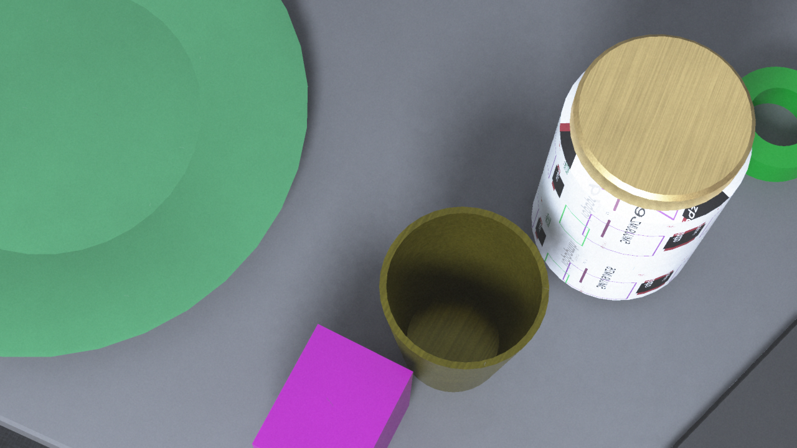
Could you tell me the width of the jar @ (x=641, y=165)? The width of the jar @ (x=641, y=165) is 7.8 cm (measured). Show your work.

Physical size ≈ 7.8 cm (given)
So the width is 7.8 cm.
